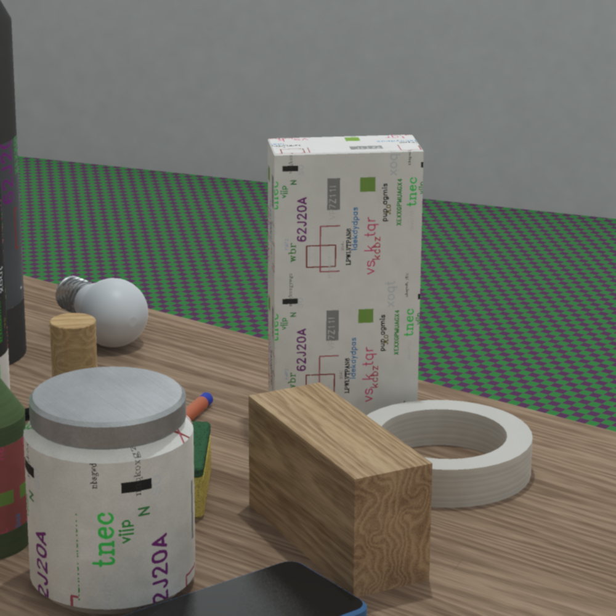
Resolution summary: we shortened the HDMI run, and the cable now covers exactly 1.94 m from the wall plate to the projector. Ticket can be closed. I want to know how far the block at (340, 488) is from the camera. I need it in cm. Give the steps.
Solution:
Actual size ≈ 8.2 cm
Endpoints: (296, 546), (382, 427)
Size in pixels = sqrt((382 - 296)^2 + (546 - 427)^2) = 147 px
Focal length ≈ 2000 px
Depth = focal length * actual size / size in pixels = 2000 * 8.2 / 147 = 111.6 cm
